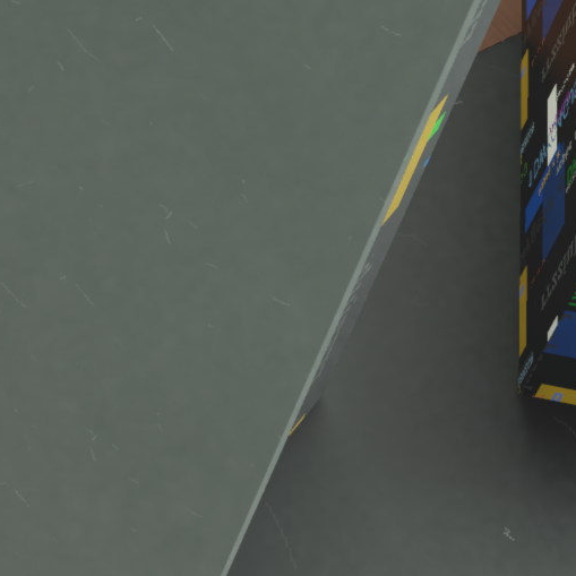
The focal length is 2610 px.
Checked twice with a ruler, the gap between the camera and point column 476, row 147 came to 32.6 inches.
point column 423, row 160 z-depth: 26.1 inches
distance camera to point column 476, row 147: 32.6 inches
